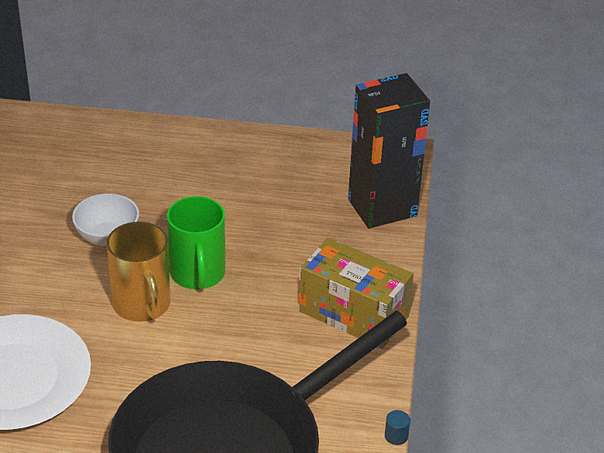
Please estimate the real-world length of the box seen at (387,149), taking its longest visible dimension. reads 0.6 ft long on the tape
0.6 ft
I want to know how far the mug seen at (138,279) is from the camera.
~4.8 ft
